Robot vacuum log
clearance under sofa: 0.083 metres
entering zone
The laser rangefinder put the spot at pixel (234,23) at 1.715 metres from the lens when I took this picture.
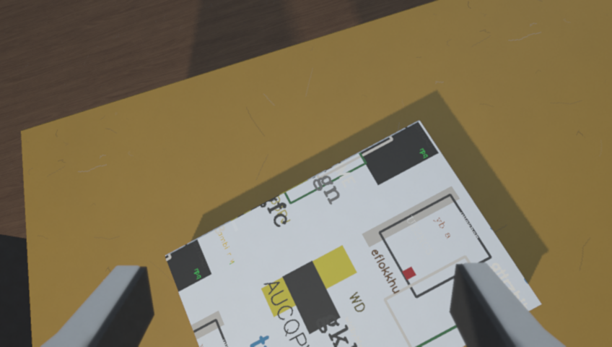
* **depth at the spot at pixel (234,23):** 1.715 metres
